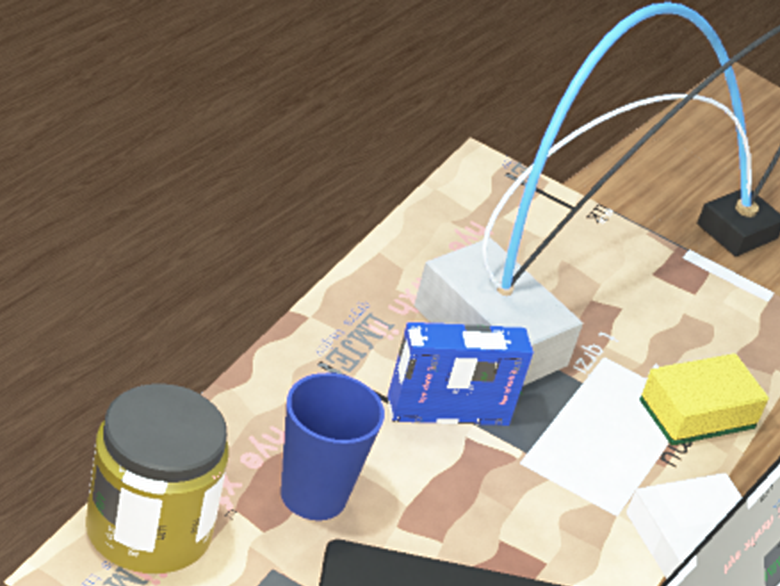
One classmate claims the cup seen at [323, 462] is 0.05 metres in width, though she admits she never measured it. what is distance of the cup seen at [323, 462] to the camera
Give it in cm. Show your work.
Physical size ≈ 6.1 cm
Opposite edges: (283, 443), (368, 449)
Size in the image = √((368 - 283)² + (449 - 443)²) = 85 px
Focal length ≈ 1970 px
Depth = focal length × physical size / size in the image = 1970 × 6.1 / 85 = 141.4 cm
